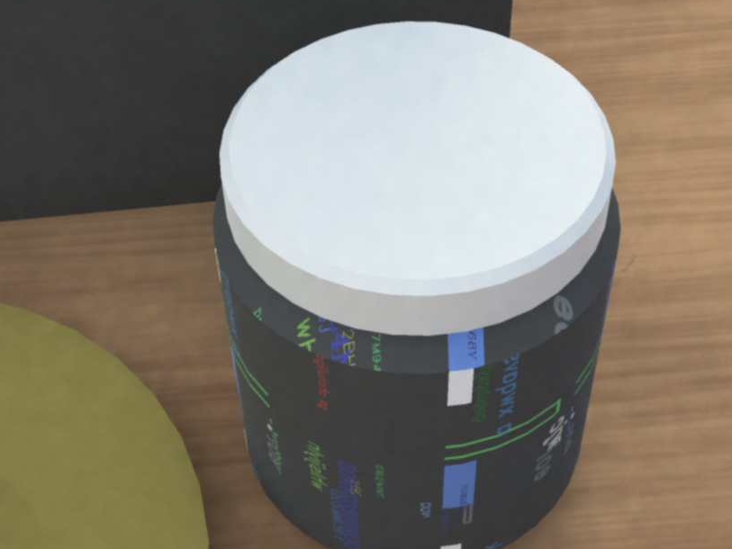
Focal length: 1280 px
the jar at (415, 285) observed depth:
22 centimeters
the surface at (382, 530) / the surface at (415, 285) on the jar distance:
7.7 centimeters
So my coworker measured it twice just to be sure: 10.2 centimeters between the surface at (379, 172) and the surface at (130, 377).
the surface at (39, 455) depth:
30.6 centimeters
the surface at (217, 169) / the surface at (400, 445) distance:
13.9 centimeters
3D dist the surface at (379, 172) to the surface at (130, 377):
10.2 centimeters
